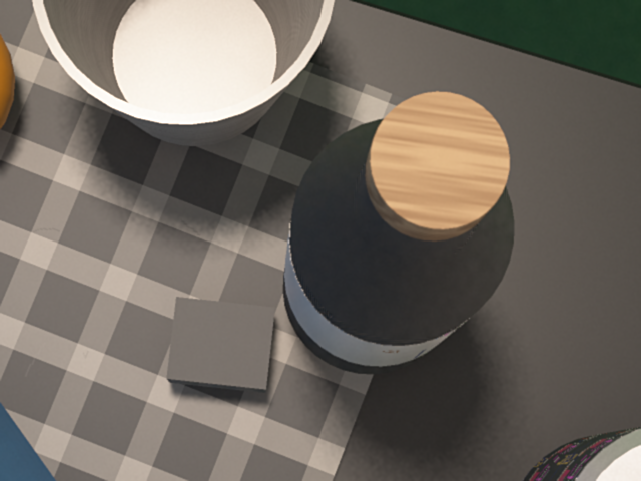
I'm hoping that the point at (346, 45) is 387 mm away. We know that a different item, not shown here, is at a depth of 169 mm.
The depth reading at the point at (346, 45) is 613 mm.
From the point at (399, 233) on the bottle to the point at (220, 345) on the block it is 194 mm.
